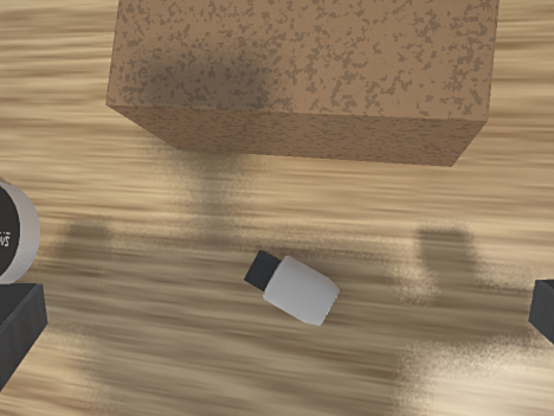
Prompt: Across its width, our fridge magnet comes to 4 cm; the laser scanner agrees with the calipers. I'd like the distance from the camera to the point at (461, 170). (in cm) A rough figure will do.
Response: 21

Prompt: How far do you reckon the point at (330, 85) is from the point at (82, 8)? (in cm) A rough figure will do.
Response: 15

